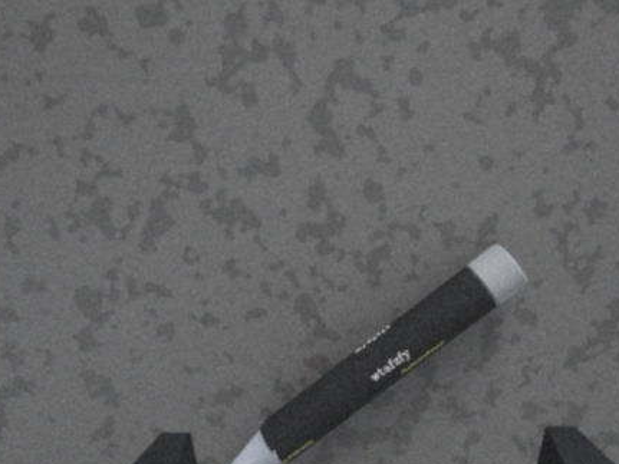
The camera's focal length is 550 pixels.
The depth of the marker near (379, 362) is 0.18 m.
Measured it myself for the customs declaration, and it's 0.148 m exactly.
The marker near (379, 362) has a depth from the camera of 0.148 m.
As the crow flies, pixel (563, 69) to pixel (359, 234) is 0.072 m.
